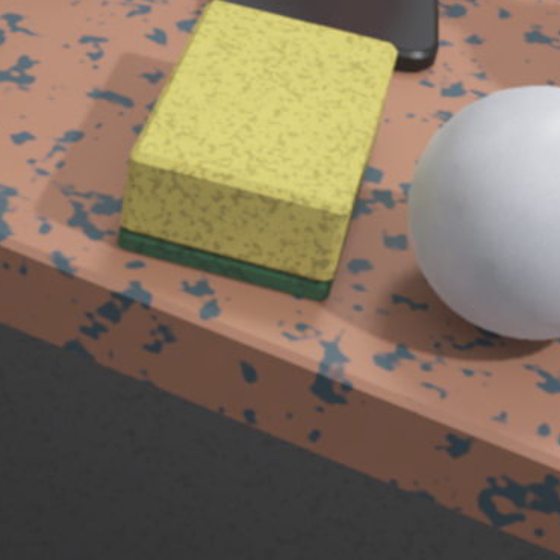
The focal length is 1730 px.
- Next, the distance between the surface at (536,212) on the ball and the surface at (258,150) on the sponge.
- Approximately 78 mm.
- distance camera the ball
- I'd estimate 420 mm.
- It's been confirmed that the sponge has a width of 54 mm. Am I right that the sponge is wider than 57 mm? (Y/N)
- N.
